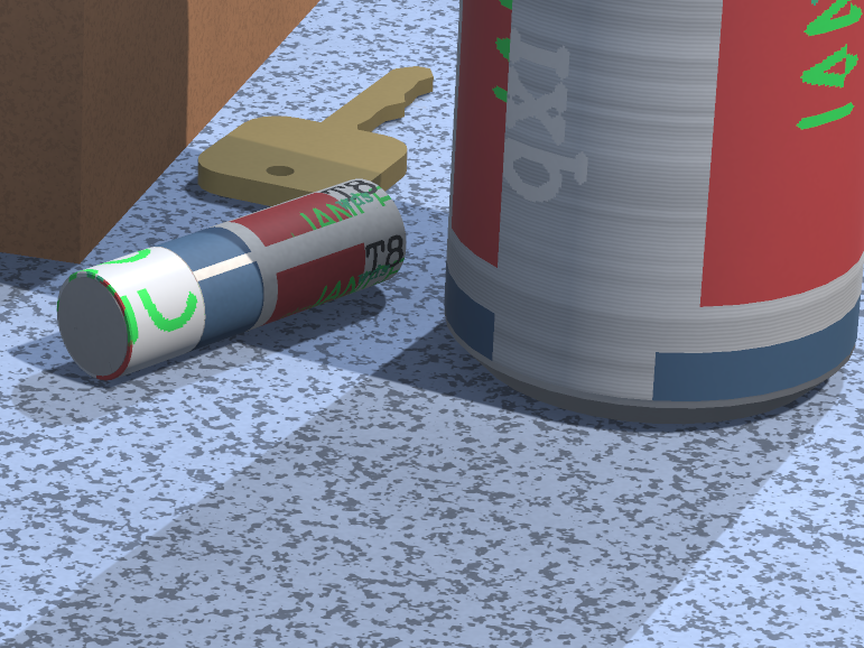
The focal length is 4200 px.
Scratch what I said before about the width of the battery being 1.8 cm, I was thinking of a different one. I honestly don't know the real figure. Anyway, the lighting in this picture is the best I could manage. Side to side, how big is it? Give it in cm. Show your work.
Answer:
Depth ≈ 54.0 cm
Edge pixels: (214, 227), (249, 330)
Size in pixels = sqrt((249 - 214)^2 + (330 - 227)^2) = 109 px
Physical size = depth * size in pixels / focal length = 54.0 * 109 / 4200 = 1.4 cm
